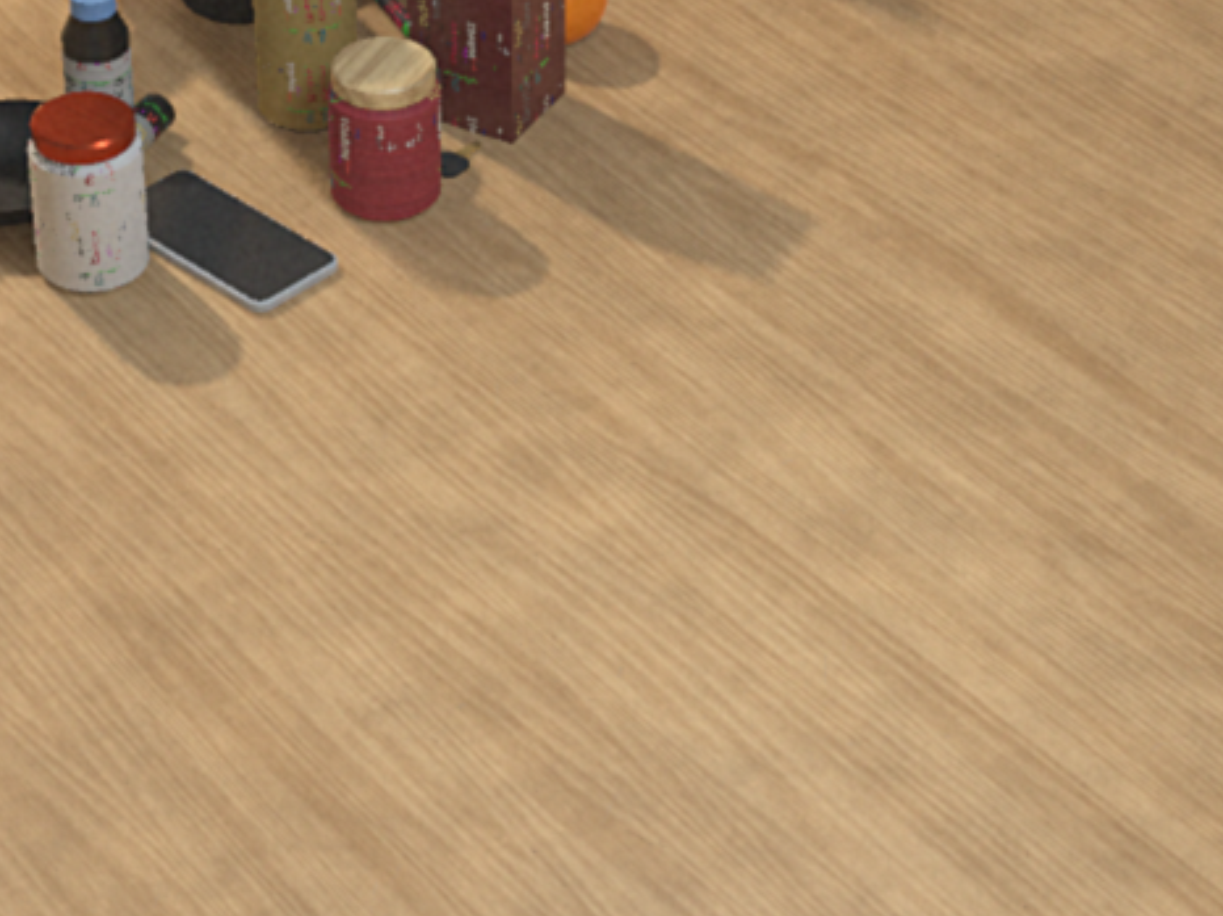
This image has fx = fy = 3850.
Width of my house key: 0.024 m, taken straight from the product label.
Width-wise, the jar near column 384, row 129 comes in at 0.07 m.
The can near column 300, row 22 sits 2.45 m from the camera.
